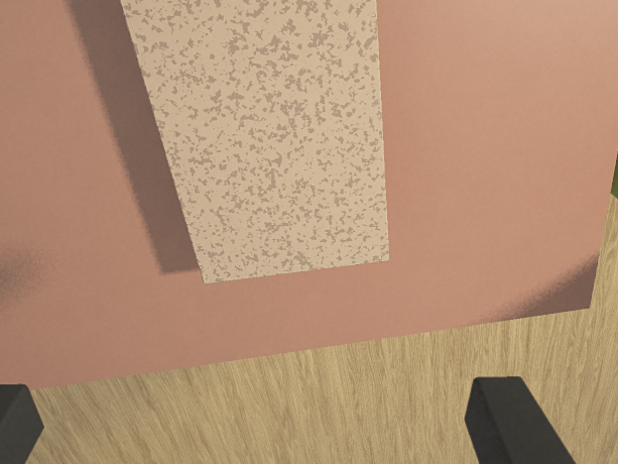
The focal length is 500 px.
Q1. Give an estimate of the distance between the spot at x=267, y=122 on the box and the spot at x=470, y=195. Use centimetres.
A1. 14.8cm

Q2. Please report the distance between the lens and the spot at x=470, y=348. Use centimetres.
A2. 125.7cm

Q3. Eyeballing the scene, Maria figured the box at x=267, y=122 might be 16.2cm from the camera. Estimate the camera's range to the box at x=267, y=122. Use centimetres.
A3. 24.4cm

